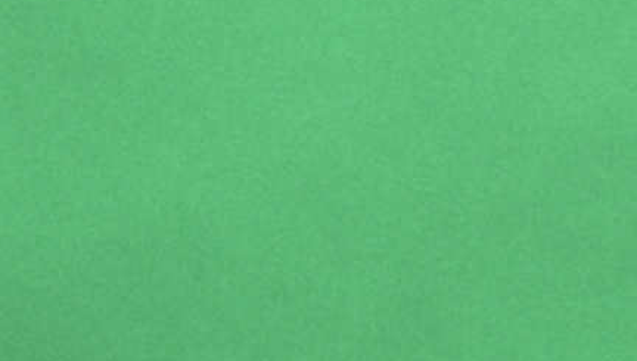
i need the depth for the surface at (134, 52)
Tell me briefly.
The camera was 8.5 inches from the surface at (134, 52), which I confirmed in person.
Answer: The z-distance from the camera to the surface at (134, 52) is 8.5 inches.
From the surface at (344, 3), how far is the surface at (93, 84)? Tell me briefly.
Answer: The 3D distance between the surface at (344, 3) and the surface at (93, 84) comes to 2.4 inches.
